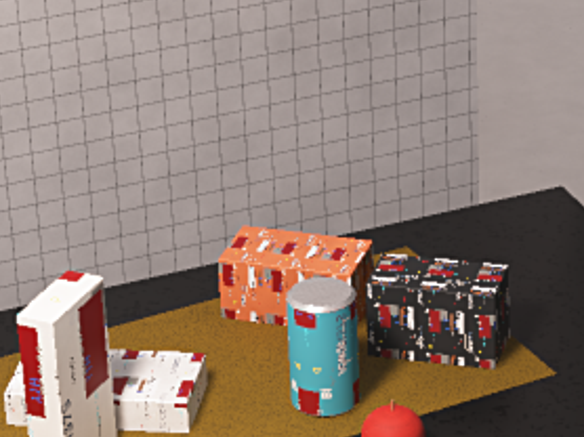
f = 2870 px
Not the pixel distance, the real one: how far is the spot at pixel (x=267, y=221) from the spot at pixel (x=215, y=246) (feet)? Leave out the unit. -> 0.2
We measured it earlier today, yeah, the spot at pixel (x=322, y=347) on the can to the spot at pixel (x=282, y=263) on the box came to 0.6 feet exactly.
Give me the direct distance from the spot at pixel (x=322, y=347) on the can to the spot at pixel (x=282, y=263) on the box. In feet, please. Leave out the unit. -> 0.6
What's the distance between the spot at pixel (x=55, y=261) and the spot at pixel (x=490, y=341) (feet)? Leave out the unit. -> 2
